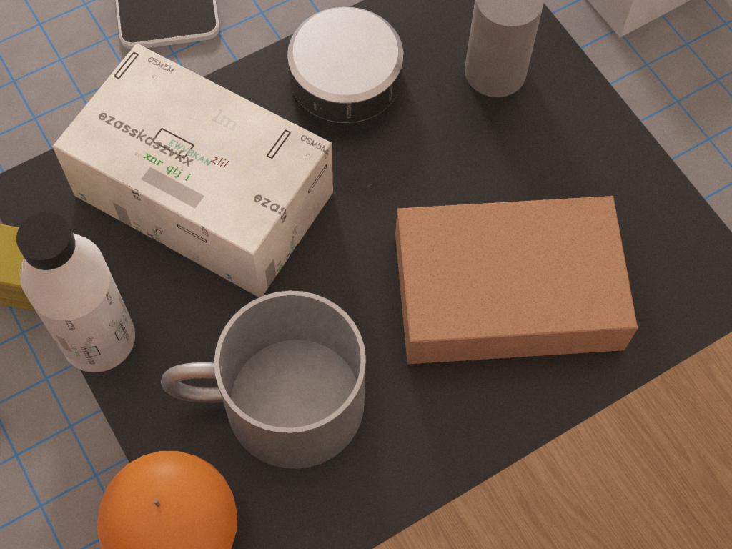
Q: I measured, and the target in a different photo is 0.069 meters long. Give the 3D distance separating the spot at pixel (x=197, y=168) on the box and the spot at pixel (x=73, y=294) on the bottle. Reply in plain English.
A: Straight-line distance, the spot at pixel (x=197, y=168) on the box to the spot at pixel (x=73, y=294) on the bottle: 0.134 meters.
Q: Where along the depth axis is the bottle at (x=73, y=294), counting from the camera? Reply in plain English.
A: Along the camera's viewing axis, the bottle at (x=73, y=294) is 0.667 meters out.
